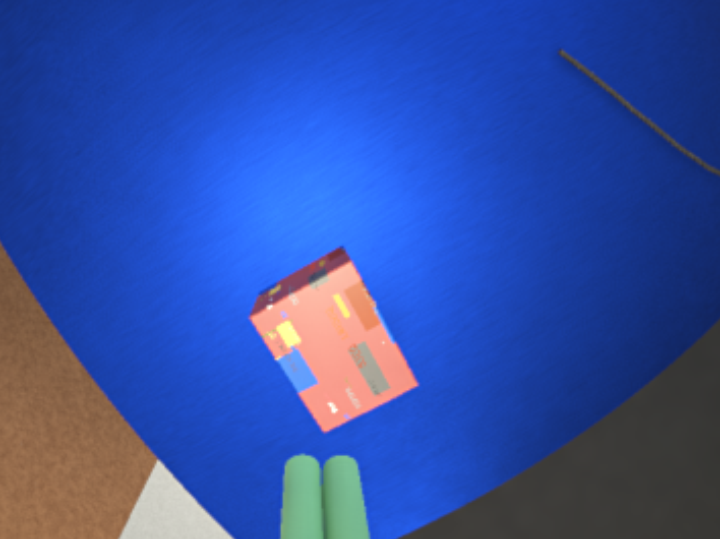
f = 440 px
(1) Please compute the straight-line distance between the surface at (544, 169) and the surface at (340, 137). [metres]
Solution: 0.136 m
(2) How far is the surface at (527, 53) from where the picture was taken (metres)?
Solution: 0.258 m
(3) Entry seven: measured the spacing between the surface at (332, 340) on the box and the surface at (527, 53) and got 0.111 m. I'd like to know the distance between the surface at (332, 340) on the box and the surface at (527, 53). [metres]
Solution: 0.111 m
